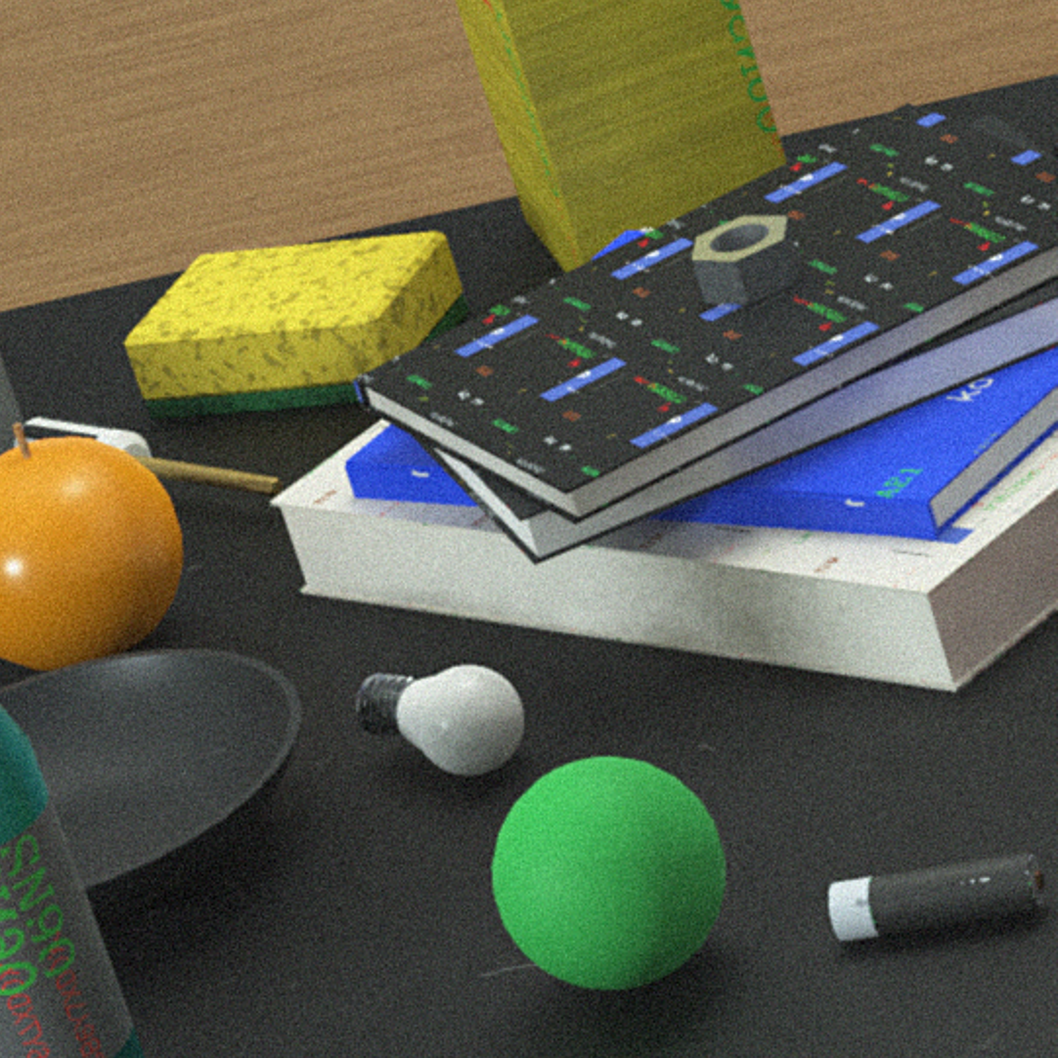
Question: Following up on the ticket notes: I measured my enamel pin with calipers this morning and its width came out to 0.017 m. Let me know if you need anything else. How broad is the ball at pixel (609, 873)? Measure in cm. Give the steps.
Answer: Depth ≈ 165.6 cm
Opposite edges: (493, 873), (724, 873)
Apparent size = 724 − 493 = 231 px
Focal length ≈ 6840 px
Real size = depth × apparent size / focal length = 165.6 × 231 / 6840 = 5.6 cm
